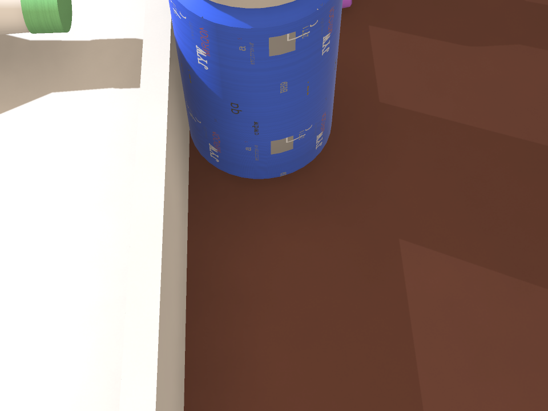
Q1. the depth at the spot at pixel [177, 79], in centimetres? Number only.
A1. 33.1

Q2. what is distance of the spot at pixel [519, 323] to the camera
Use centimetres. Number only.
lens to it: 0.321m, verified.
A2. 32.1

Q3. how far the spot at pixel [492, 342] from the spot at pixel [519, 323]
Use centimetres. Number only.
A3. 1.5

